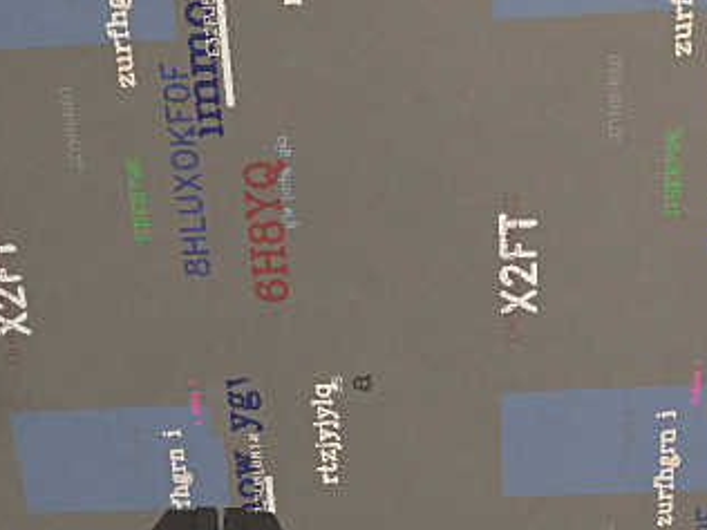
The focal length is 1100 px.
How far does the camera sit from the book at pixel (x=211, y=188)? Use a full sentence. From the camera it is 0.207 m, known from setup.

The book at pixel (x=211, y=188) is at a depth of 0.207 m.

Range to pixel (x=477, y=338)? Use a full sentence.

In camera coordinates, pixel (x=477, y=338) has a depth of 0.219 m.

